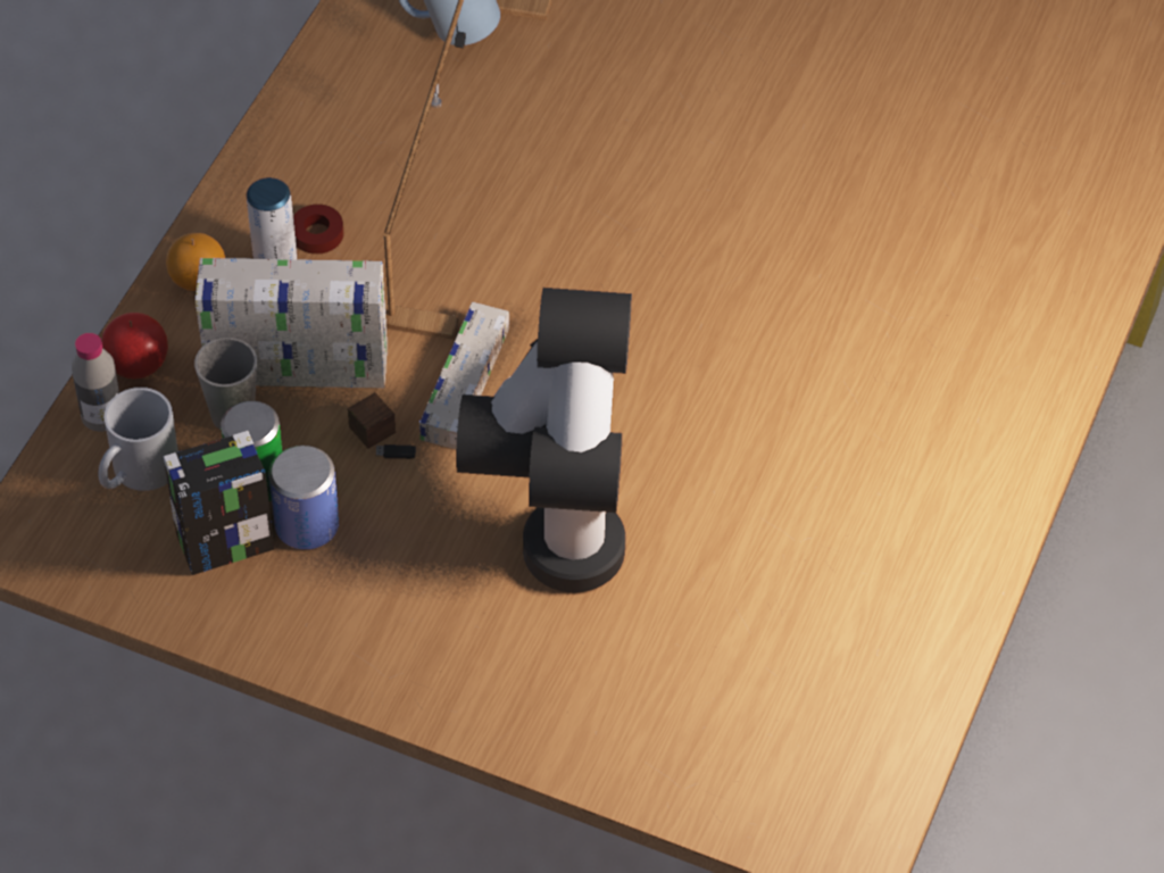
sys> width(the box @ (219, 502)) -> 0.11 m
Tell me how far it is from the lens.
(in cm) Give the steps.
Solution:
Real size: about 11.0 cm (your figure)
Edges: (174, 516), (266, 488)
Apparent size = sqrt((266 - 174)^2 + (516 - 488)^2) = 96 px
Focal length: about 3050 px
Depth = focal length * real size / apparent size = 3050 * 11.0 / 96 = 349.5 cm
